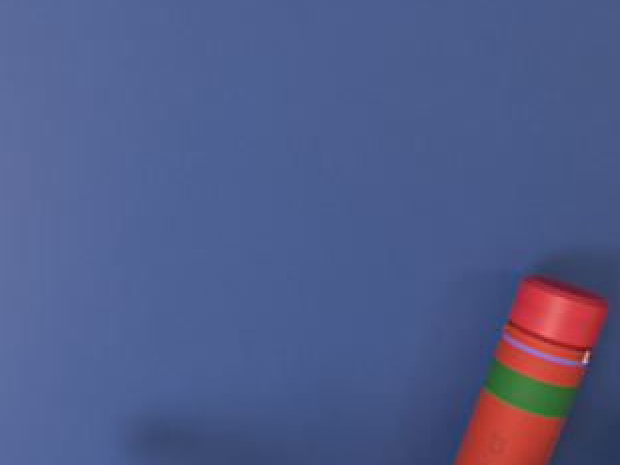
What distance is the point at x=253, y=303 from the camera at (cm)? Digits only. 16.5
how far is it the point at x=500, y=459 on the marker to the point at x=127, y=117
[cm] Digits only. 9.6
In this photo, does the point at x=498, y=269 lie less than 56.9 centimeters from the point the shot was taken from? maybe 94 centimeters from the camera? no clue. yes
